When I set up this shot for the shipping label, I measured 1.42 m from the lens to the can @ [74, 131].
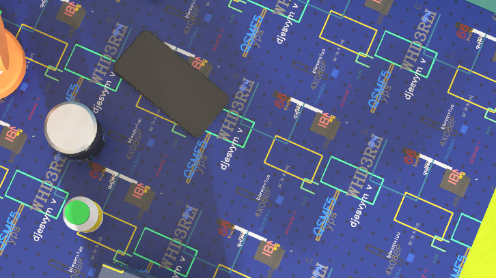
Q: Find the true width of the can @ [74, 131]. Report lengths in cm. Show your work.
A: Depth ≈ 142.0 cm (your figure)
Opposite edges: (56, 150), (93, 113)
Size in pixels = √((93 - 56)² + (150 - 113)²) = 52 px
Focal length ≈ 980 px
True size = depth · size in pixels / focal length = 142.0 · 52 / 980 = 7.5 cm
